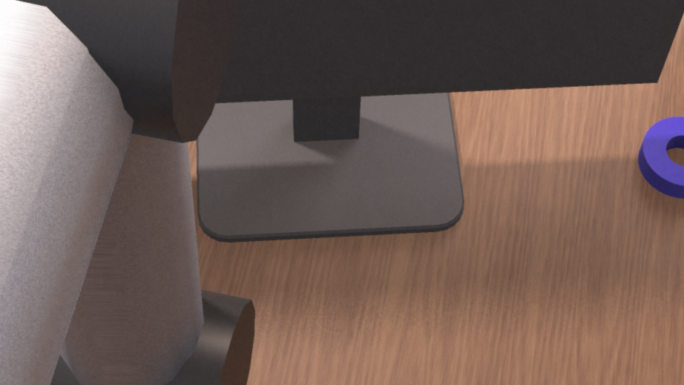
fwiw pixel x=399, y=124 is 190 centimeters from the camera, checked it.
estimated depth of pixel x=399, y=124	190 centimeters
